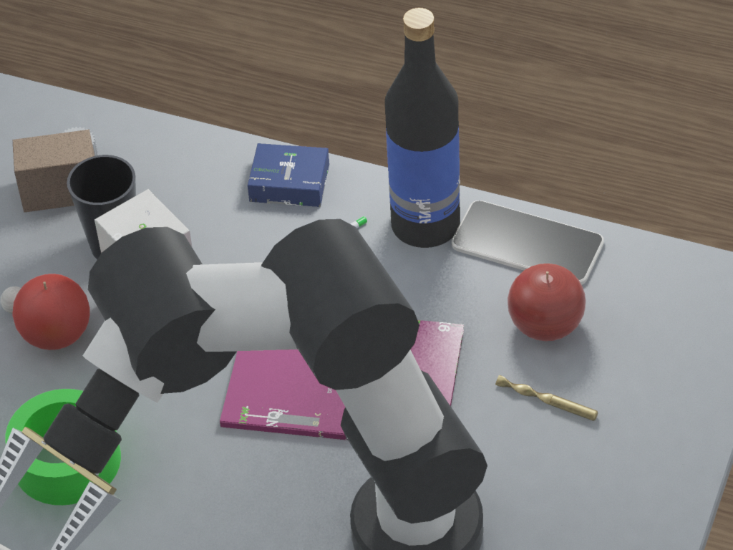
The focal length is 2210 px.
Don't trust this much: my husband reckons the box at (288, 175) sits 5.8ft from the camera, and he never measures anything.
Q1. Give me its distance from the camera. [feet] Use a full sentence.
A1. The camera sees the box at (288, 175) at a depth of 8ft.

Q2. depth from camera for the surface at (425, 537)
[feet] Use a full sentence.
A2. The depth at the surface at (425, 537) is 6.9ft.

